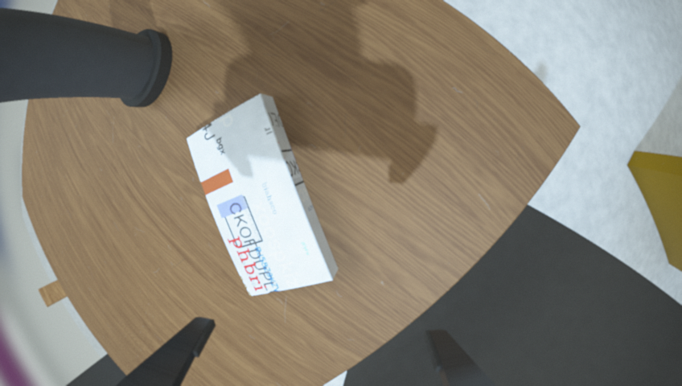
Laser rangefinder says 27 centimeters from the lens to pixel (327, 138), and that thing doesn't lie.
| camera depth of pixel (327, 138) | 27 centimeters. |
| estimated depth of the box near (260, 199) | 26.7 centimeters. |
